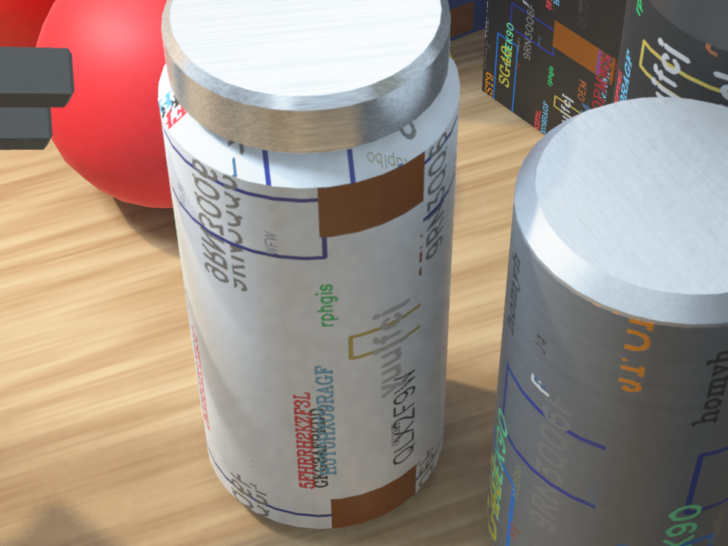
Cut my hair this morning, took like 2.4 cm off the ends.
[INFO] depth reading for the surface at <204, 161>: 30.7 cm.
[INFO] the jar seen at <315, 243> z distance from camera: 31.3 cm.
